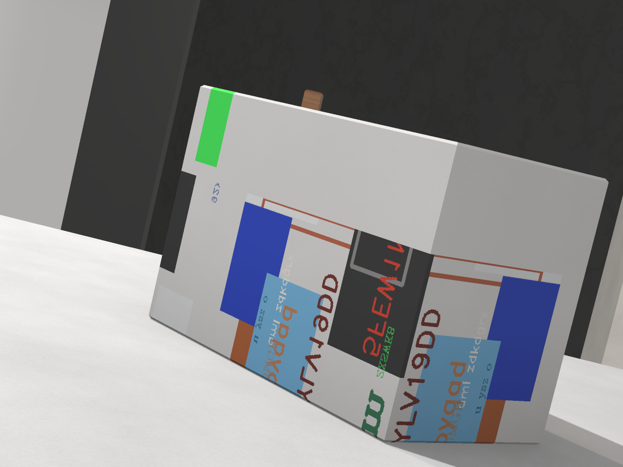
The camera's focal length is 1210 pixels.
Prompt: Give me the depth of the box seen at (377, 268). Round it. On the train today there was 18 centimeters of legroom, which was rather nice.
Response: 32 centimeters.

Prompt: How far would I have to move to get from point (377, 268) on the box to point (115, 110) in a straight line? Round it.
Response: 319 centimeters.

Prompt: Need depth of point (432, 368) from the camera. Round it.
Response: 32 centimeters.

